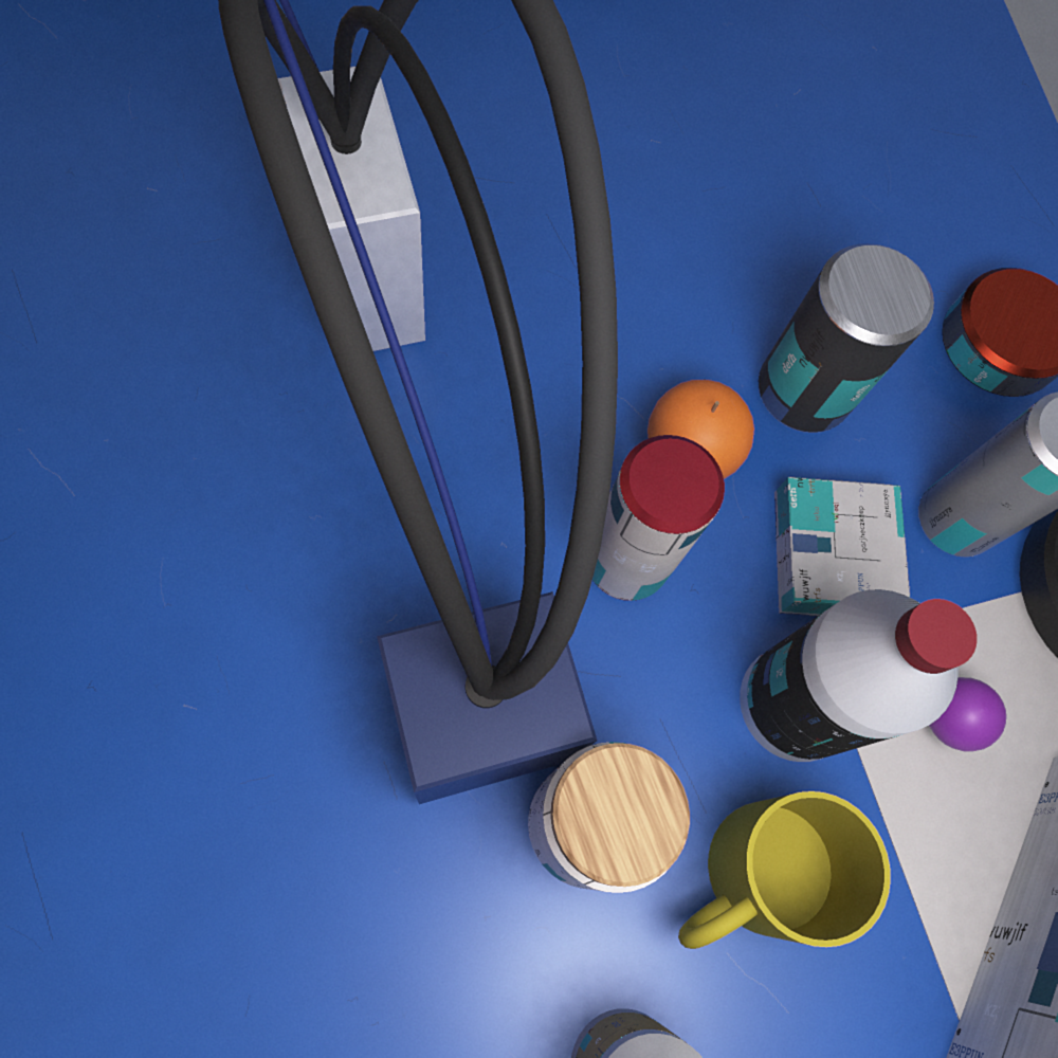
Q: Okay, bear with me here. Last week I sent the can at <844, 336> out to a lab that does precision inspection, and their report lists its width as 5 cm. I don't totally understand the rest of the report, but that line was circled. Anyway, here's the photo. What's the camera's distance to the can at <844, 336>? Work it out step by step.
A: True size ~ 5.0 cm (from the question)
Edge pixels: (802, 302), (883, 374)
Size in pixels = sqrt((883 - 802)**2 + (374 - 302)**2) = 108 px
Focal length ~ 970 px
Distance from the camera = focal length * true size / size in pixels = 970 * 5.0 / 108 = 44.9 cm
